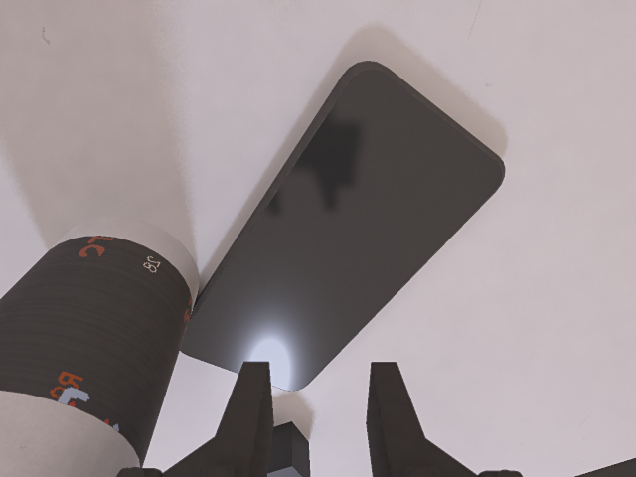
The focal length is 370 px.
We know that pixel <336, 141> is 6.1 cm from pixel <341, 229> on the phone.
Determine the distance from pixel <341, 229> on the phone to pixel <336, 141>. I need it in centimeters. 6.1
